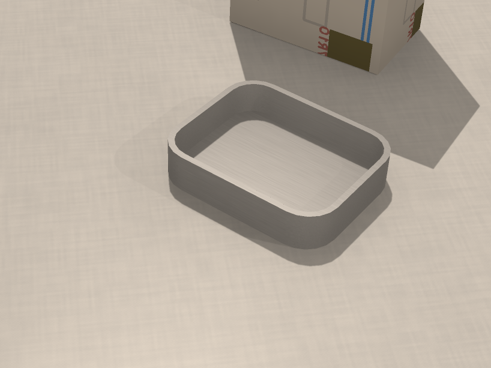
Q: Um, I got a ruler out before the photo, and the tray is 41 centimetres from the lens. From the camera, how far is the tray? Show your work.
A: Distance from the camera = 41.0 cm (as stated)
There's nothing to calculate: the depth is 41.0 cm.
